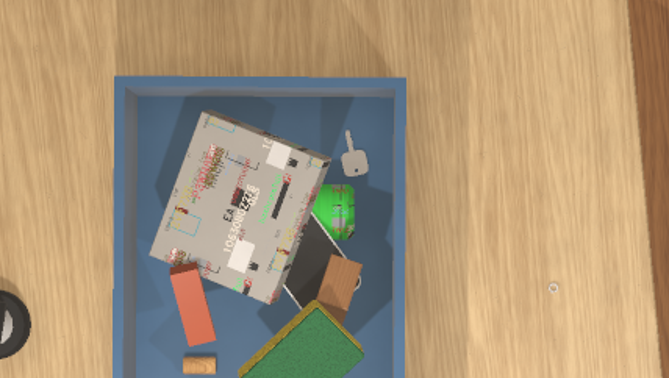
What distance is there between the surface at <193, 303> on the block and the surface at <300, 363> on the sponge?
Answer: 0.13m
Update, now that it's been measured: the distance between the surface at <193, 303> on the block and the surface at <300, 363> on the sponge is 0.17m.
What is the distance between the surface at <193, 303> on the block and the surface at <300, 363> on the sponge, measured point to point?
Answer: 0.17m
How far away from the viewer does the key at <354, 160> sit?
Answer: 3.9m
